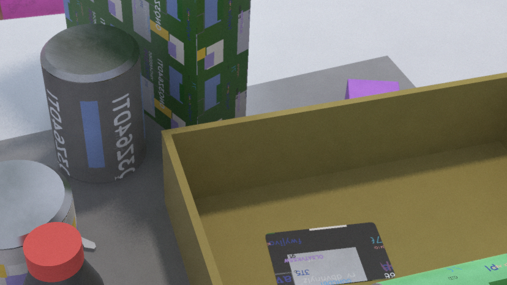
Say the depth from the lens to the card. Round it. Its depth is about 58 cm.
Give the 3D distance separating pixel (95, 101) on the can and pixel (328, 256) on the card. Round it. My estimate is 21 cm.
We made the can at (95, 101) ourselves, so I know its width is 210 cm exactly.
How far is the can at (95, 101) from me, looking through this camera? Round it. Approximately 58 cm.
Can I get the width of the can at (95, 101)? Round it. It looks closer to 7 cm, so I'd double-check that 210 cm.
